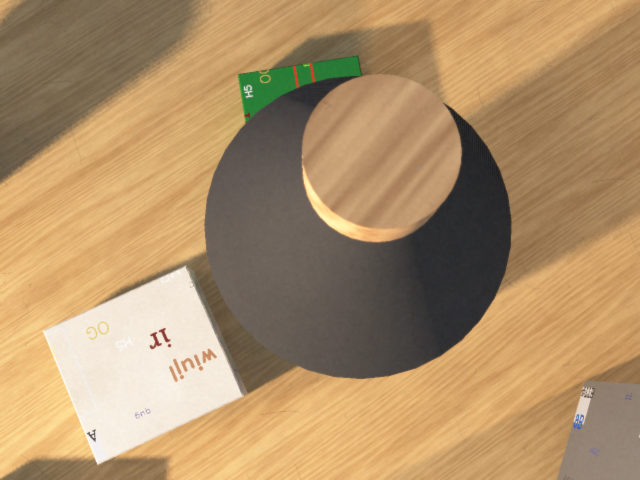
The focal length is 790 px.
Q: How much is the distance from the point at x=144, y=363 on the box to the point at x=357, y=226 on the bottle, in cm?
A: It's about 30 centimetres.
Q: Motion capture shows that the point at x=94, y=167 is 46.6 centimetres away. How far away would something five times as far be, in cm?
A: Going by the figure you gave, it's 233 centimetres.
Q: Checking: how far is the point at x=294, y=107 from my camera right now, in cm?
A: The camera is 20.9 centimetres from the point at x=294, y=107.
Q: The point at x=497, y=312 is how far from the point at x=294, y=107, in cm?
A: Straight line: 28 centimetres.
